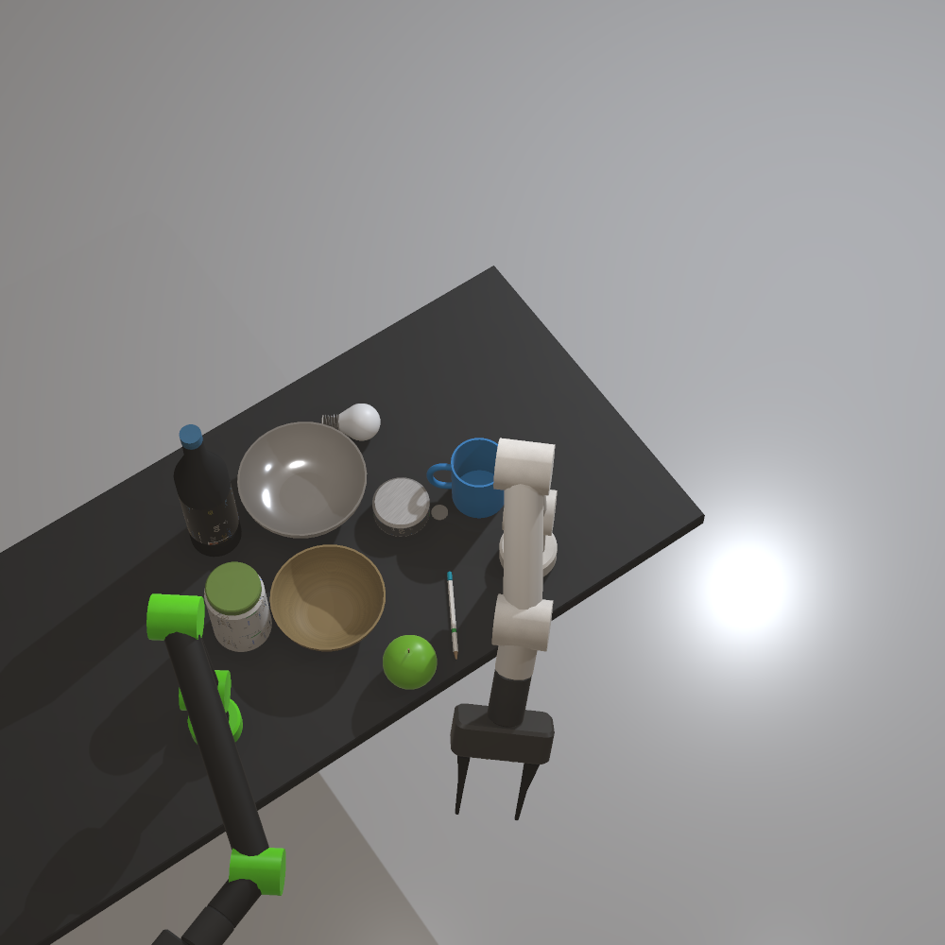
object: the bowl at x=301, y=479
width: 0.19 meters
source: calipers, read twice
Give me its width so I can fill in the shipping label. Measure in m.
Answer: 0.19 meters
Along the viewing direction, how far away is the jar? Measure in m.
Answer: 2.81 meters
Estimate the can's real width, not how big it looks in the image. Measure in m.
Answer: 0.08 meters
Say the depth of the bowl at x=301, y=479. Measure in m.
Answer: 3.06 meters
